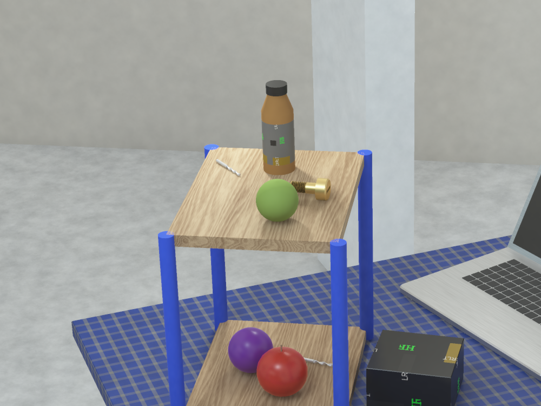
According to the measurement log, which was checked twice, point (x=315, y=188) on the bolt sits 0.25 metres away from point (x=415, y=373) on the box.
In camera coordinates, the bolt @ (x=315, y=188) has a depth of 1.76 metres.
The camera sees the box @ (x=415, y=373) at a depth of 1.81 metres.
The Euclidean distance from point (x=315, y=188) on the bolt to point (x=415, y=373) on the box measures 0.25 metres.
